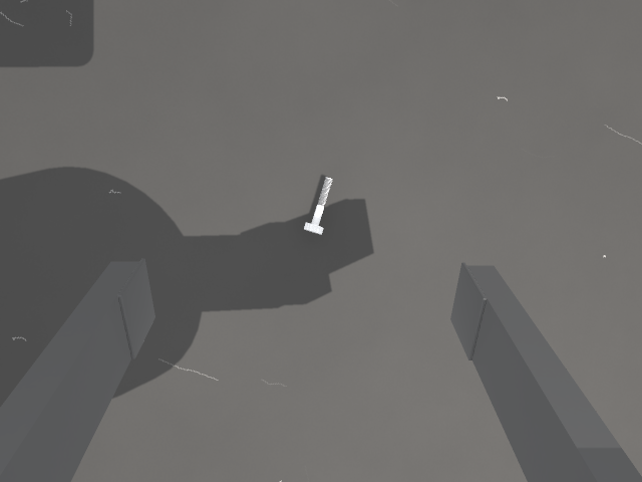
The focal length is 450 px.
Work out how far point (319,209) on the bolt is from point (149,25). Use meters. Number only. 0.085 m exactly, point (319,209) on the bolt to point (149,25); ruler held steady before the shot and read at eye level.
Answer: 0.085
